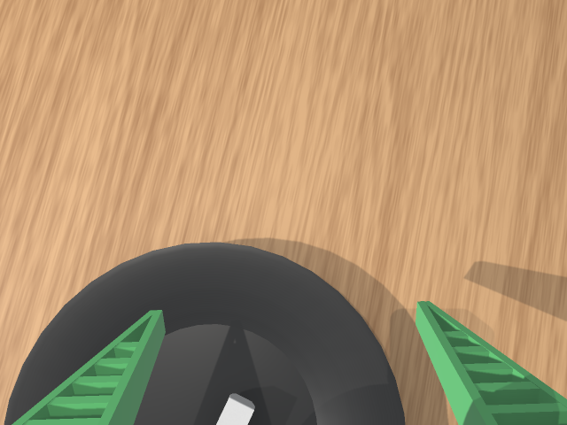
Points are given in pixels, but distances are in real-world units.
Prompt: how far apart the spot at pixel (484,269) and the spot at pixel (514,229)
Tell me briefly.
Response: 2.7 centimeters

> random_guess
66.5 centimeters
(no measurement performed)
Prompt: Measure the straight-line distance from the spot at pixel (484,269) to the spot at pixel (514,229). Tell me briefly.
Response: Approximately 2.7 centimeters.

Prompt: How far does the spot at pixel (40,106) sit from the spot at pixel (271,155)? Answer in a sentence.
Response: I'd say 12.6 centimeters.

